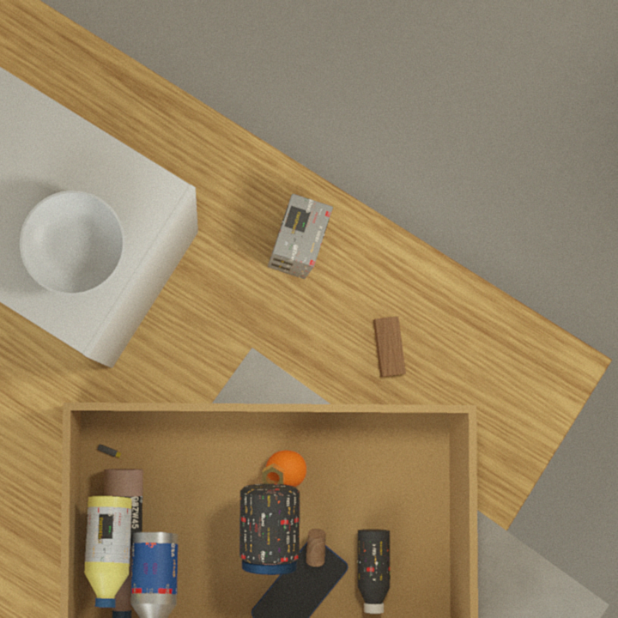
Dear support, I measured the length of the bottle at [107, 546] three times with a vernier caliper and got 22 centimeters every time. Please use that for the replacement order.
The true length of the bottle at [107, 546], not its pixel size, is 22 centimeters.
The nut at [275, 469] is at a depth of 292 centimeters.
